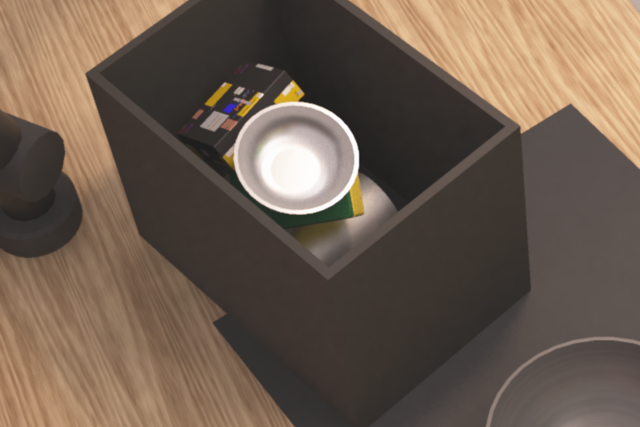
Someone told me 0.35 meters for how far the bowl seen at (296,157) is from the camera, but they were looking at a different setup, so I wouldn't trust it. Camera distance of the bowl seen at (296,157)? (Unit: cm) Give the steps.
Actual size ≈ 10.0 cm
Edges: (234, 158), (357, 158)
Apparent size = 357 − 234 = 123 px
Focal length ≈ 1910 px
Depth = focal length × actual size ÷ apparent size = 1910 × 10.0 ÷ 123 = 155.3 cm
